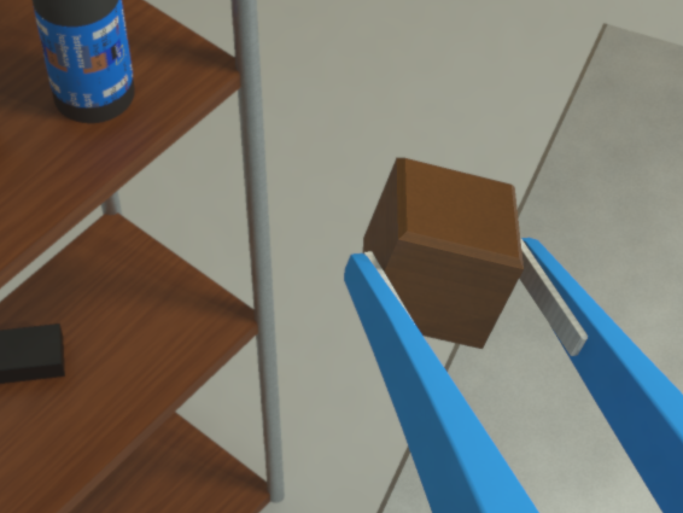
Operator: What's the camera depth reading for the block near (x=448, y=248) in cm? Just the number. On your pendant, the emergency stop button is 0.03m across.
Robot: 29.4
